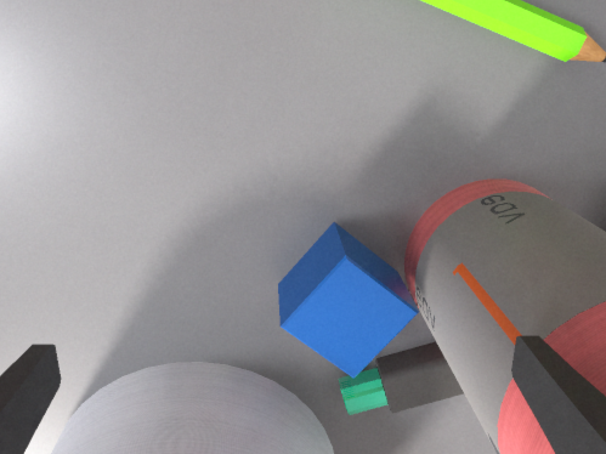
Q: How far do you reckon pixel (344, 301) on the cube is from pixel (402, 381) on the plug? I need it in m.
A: about 0.049 meters
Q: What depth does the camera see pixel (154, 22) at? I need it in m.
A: about 0.164 meters
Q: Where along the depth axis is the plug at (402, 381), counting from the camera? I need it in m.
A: about 0.197 meters
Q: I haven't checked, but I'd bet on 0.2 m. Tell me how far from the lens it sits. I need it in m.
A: about 0.197 meters
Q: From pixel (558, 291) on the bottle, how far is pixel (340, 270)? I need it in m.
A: about 0.061 meters
